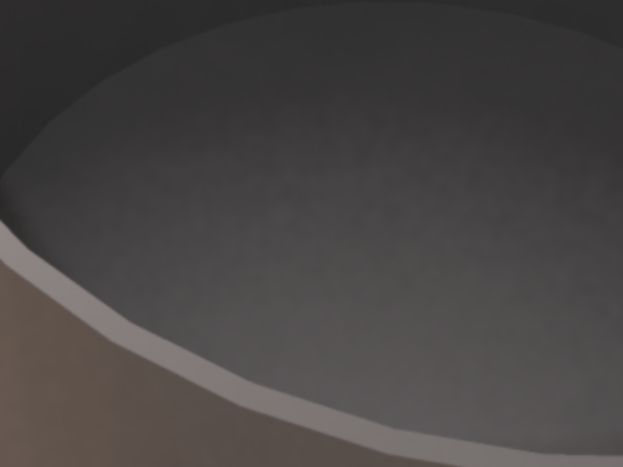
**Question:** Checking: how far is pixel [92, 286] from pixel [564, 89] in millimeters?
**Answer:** 97mm.

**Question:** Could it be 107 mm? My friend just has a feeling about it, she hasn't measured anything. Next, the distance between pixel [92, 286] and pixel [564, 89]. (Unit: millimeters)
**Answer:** 97mm.

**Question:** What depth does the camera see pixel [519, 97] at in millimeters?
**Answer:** 336mm.

